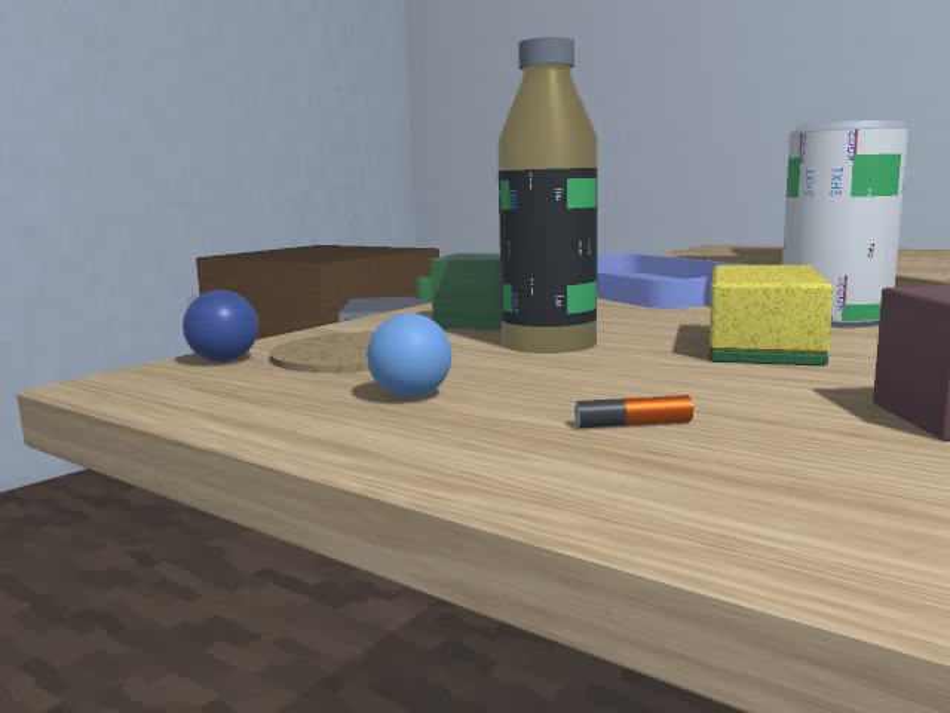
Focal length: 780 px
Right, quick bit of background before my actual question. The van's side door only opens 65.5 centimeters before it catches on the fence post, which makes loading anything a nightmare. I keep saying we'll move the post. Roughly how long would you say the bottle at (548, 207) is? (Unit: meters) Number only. 0.166
